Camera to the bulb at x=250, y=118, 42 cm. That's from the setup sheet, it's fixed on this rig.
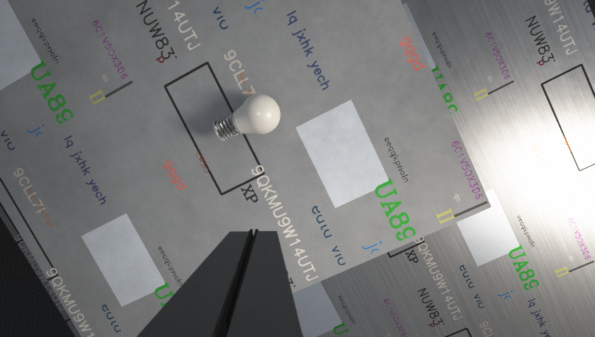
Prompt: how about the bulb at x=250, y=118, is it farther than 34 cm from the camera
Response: Yes.

